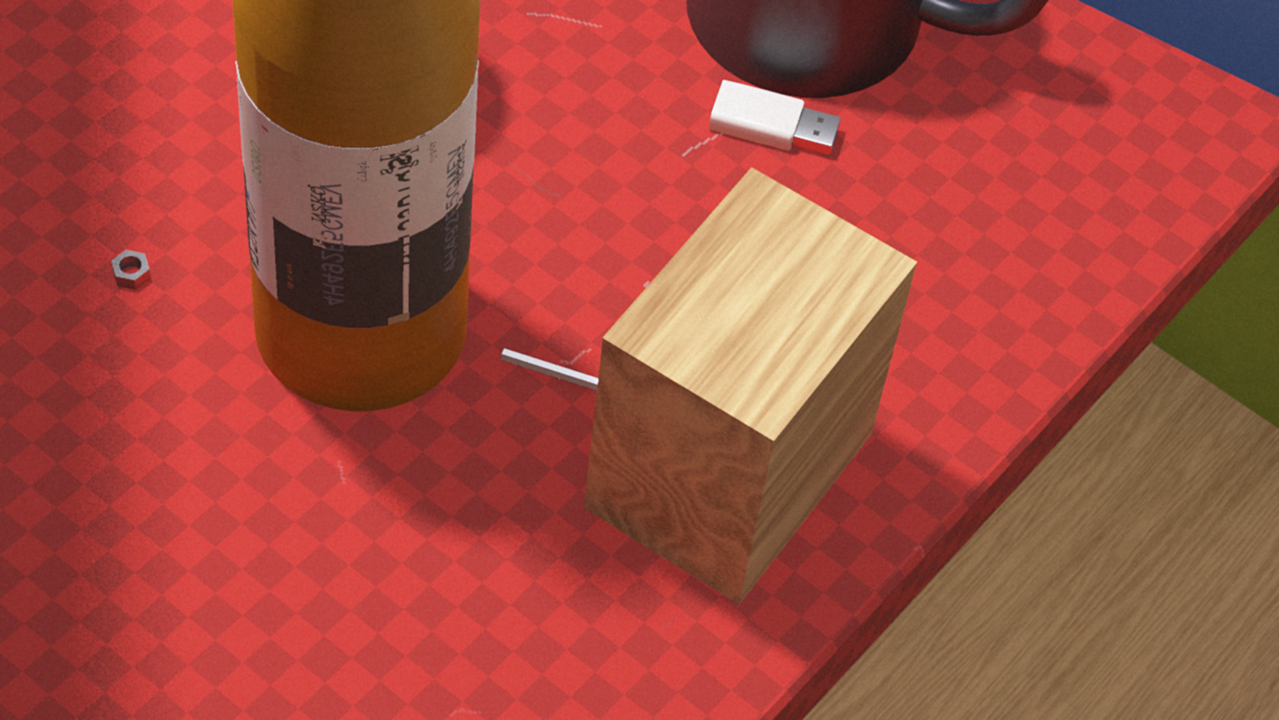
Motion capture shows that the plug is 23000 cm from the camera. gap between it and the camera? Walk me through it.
23000 cm can't be right, so I'll go by the picture.
True span ≈ 3.7 cm
Endpoints: (715, 104), (835, 136)
Span in the image = √((835 - 715)² + (136 - 104)²) = 124 px
Focal length ≈ 2750 px
Distance from the camera = focal length × true span / span in the image = 2750 × 3.7 / 124 = 82.1 cm
